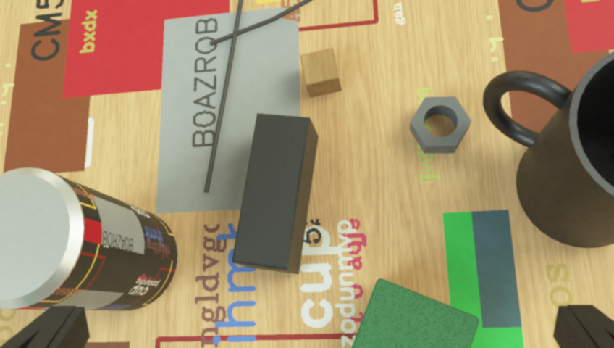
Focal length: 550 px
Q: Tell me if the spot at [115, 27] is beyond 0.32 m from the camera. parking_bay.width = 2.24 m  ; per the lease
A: yes
